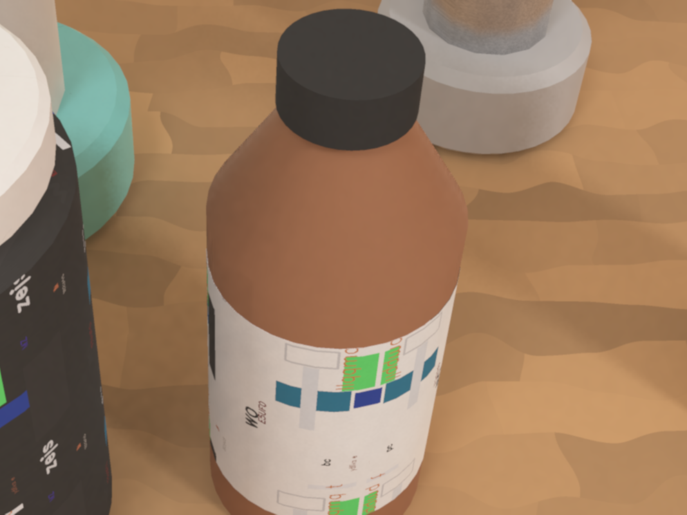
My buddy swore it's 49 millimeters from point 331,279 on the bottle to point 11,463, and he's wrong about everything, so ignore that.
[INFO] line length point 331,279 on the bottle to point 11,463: 78 millimeters
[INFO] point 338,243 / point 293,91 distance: 33 millimeters
